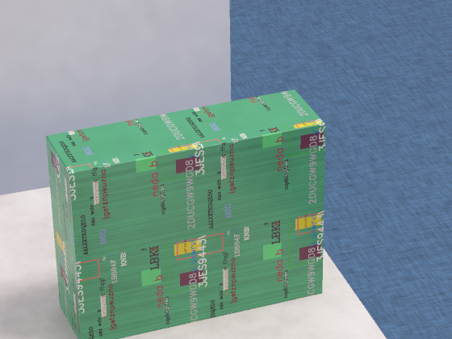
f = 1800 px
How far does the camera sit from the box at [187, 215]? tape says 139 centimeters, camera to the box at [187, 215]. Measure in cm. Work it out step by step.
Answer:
Distance = 139.0 cm, as given
No estimate is needed, so the answer is 139.0 cm.
